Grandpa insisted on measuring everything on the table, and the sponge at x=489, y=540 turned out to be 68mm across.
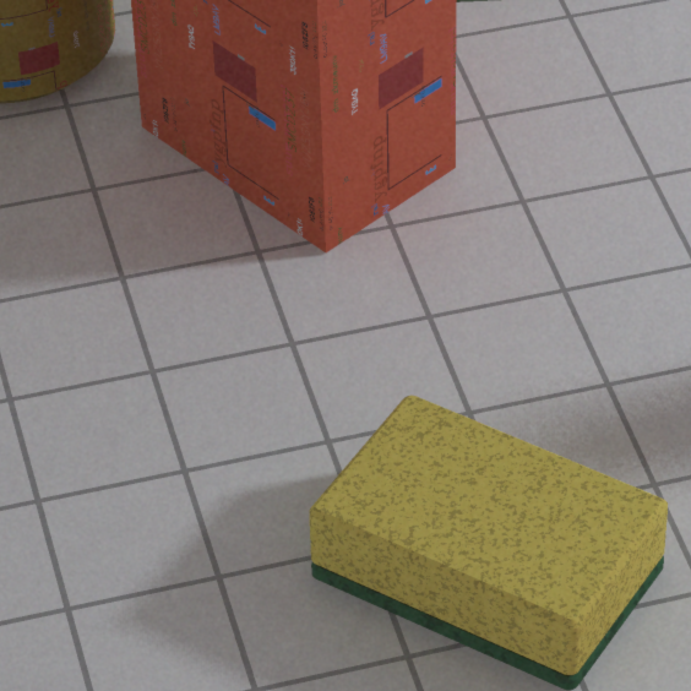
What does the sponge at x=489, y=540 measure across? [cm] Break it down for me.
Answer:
Physical size ≈ 6.8 cm (given)
No estimate is needed, so the answer is 6.8 cm.
